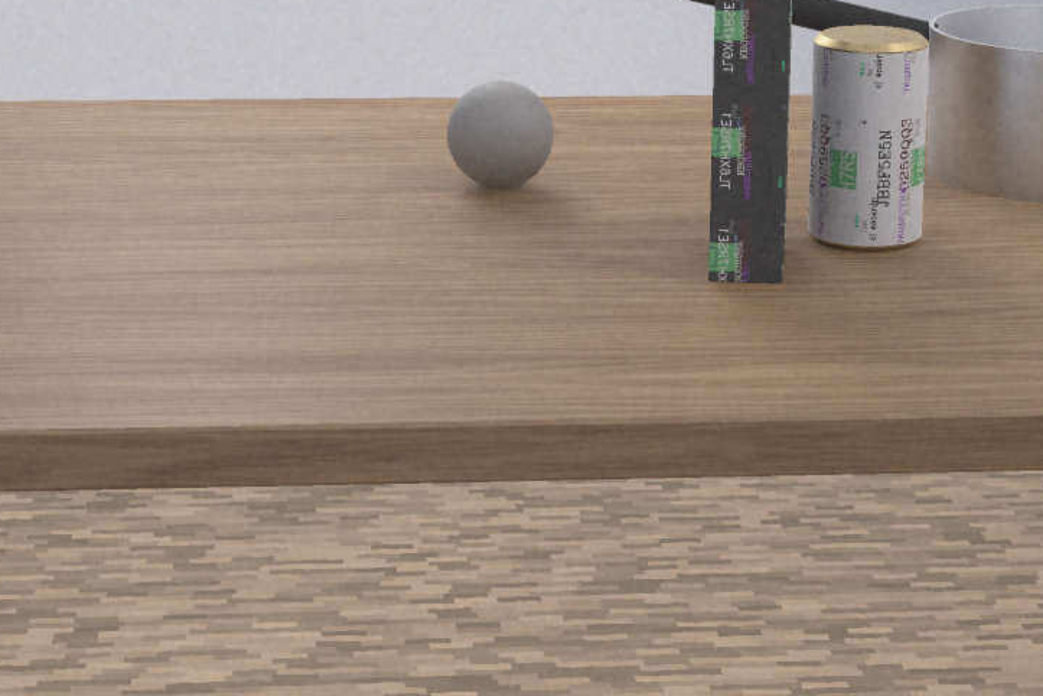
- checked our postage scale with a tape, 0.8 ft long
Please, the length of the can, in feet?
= 0.4
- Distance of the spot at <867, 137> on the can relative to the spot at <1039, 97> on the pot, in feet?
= 0.6
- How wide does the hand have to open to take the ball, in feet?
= 0.2
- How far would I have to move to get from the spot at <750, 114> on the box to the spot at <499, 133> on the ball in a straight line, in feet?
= 0.8
